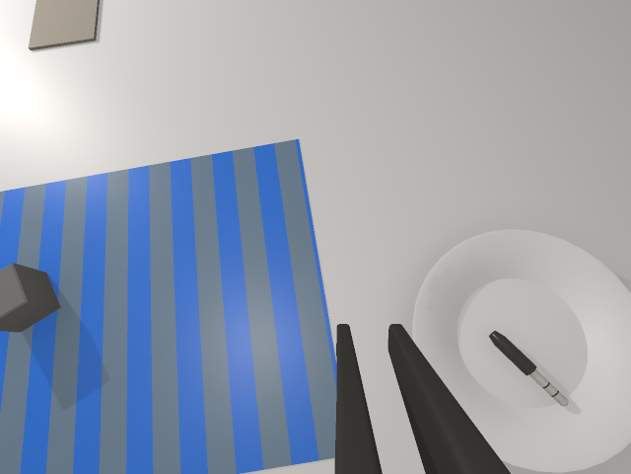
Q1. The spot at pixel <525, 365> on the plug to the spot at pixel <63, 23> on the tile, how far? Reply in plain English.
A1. Estimated: 58 centimetres.

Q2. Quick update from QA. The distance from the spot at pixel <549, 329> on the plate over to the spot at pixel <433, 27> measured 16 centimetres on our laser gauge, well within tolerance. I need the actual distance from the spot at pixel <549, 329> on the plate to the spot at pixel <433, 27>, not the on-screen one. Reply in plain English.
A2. Based on your figure, 16 centimetres.

